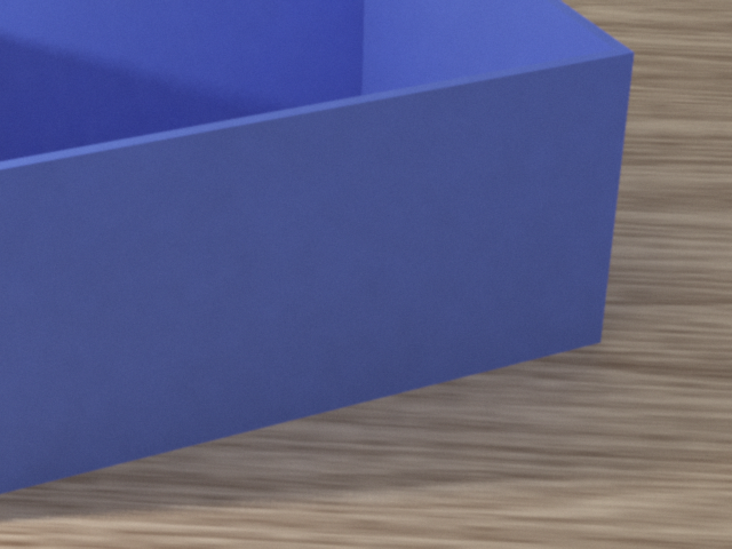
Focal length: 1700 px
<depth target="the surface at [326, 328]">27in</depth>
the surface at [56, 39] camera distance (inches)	33
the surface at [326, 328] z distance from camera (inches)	27
